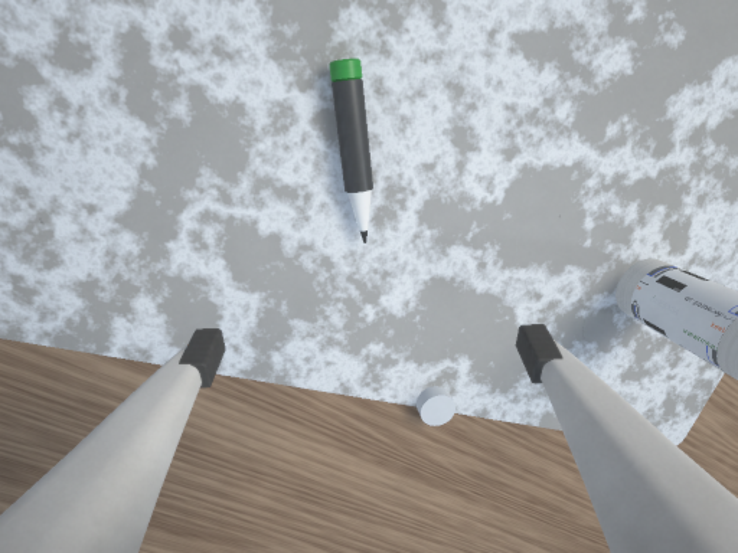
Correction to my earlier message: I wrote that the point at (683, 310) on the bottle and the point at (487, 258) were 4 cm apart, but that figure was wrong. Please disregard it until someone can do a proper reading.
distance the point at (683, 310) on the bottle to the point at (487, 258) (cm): 11
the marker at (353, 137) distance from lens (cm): 23
